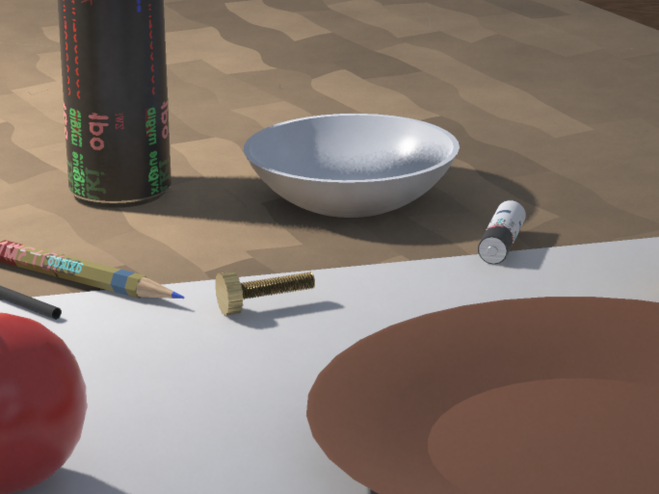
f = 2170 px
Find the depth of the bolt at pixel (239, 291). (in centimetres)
96 cm
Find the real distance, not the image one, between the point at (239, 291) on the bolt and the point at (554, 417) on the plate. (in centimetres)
17 cm
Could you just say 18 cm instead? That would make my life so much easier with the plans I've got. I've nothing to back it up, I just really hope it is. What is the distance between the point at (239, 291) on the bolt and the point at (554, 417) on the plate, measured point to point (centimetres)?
17 cm
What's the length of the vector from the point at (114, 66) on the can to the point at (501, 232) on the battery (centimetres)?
21.1 cm
